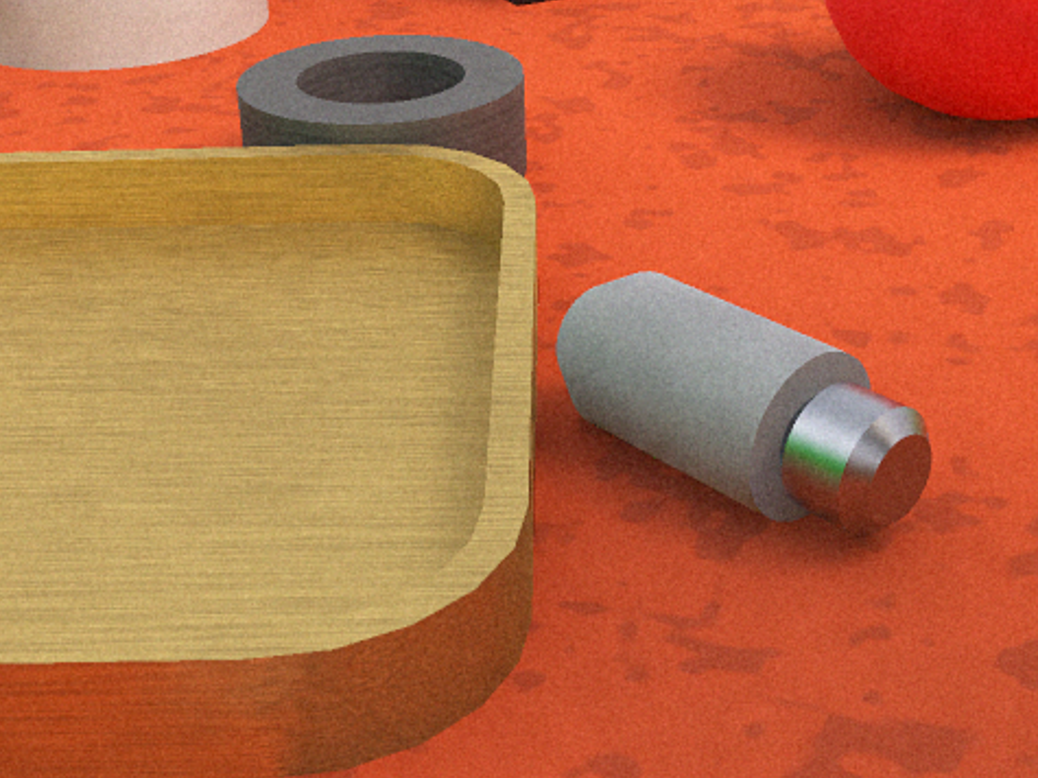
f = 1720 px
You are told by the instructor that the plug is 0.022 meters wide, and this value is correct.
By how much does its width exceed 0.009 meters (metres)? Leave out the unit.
0.013
